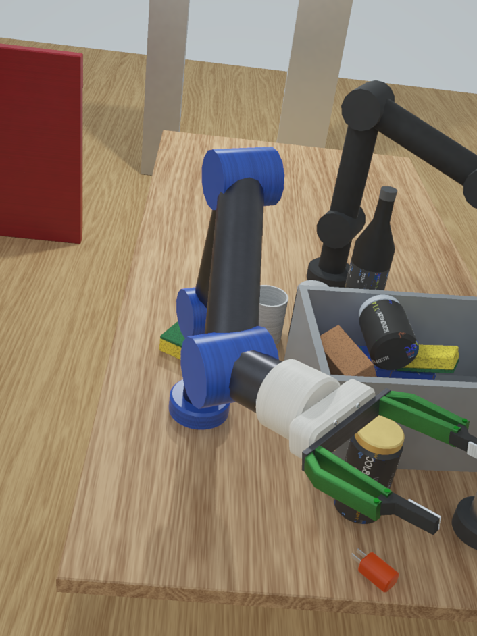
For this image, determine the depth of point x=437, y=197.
3.72 m

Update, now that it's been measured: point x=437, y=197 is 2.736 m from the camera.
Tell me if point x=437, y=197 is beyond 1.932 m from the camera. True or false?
True

